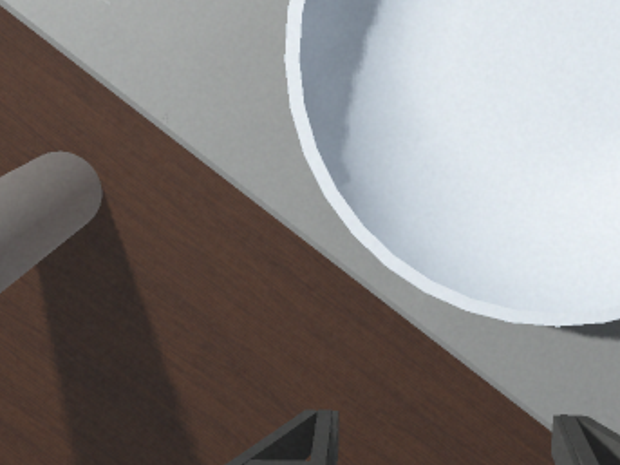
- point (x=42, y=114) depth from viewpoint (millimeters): 1176
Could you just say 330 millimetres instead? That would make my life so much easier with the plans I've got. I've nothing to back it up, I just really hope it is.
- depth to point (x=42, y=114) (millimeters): 1176
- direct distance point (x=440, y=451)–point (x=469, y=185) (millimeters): 1030
